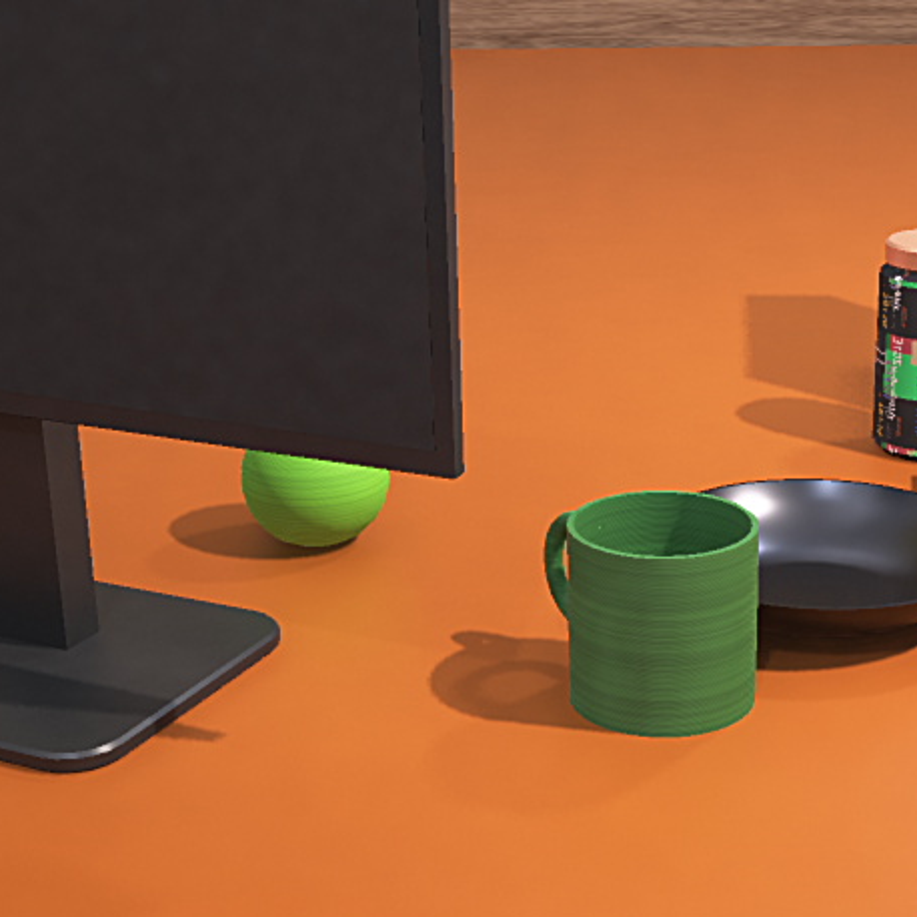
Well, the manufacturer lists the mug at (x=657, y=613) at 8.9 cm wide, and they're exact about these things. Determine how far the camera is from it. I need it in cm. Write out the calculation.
True span = 8.9 cm, as given
Opposite edges: (563, 614), (755, 614)
Apparent span = 755 - 563 = 192 px
Focal length ~ 1890 px
Distance = focal length * true span / apparent span = 1890 * 8.9 / 192 = 87.6 cm
